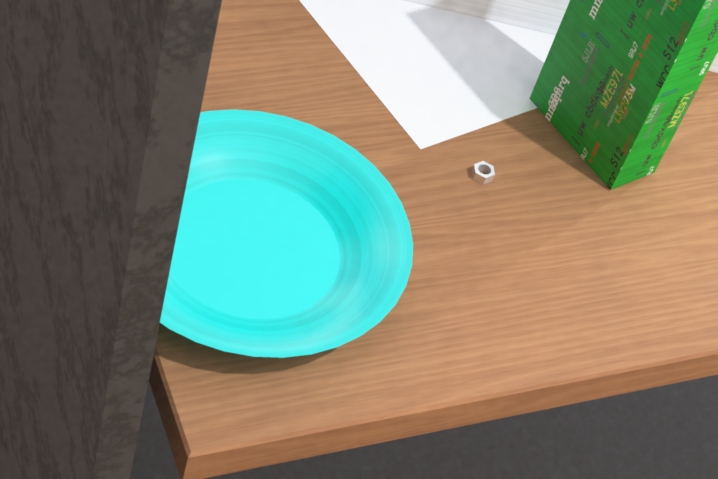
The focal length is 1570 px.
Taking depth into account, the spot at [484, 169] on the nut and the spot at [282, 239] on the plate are 15.4 cm apart.
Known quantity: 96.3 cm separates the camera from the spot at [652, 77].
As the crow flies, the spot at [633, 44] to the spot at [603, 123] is 6.6 cm.
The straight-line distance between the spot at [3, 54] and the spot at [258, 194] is 17.9 cm.
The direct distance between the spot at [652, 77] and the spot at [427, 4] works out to 20.8 cm.
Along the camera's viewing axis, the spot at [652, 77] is 96.3 cm out.
